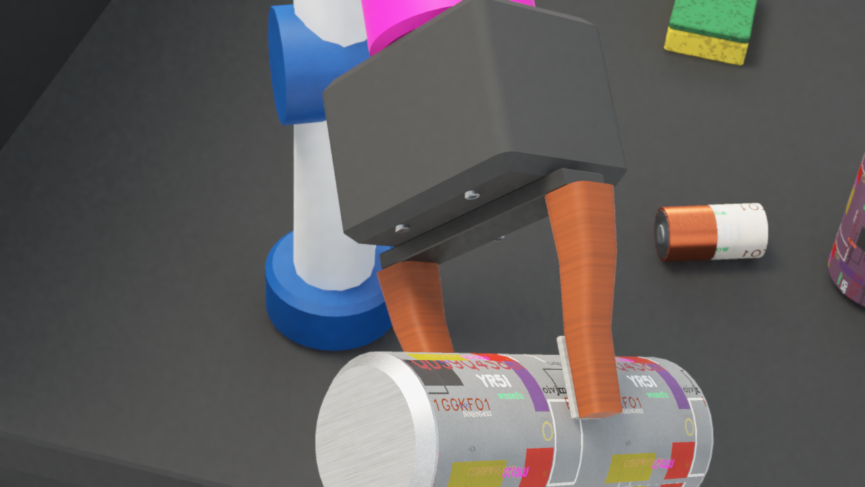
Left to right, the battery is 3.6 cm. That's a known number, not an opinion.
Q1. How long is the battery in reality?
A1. Approximately 7.5 cm.

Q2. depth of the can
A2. Approximately 48.6 cm.

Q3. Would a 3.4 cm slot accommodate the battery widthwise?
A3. Nope.

